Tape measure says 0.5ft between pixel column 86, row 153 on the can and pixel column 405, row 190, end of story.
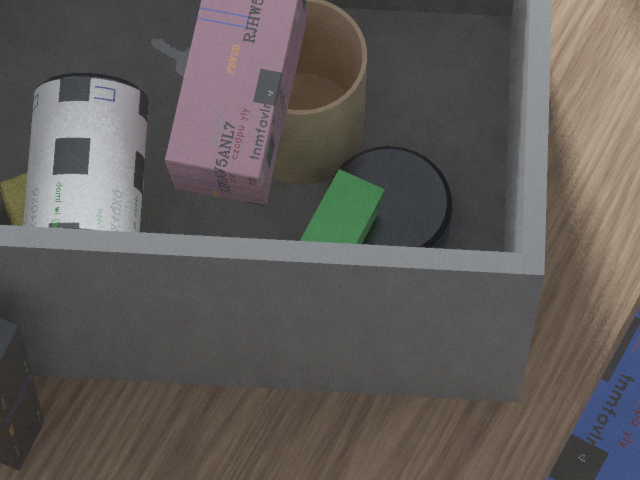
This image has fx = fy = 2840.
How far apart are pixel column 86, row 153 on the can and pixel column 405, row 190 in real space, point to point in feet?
0.5ft

